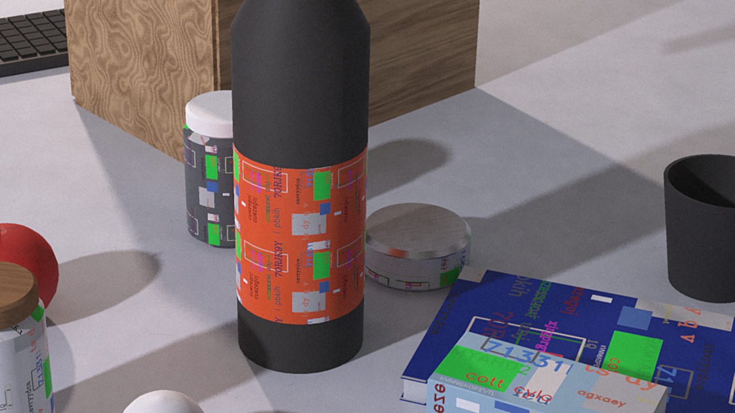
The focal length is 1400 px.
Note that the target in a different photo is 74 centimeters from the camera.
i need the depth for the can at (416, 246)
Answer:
I'd say 103.6 centimeters.
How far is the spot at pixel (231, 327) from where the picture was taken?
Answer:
Looks like 99.8 centimeters.
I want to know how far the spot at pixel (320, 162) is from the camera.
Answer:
87.7 centimeters, roughly.
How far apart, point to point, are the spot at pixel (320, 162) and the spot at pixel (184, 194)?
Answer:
About 32.6 centimeters, straight-line.
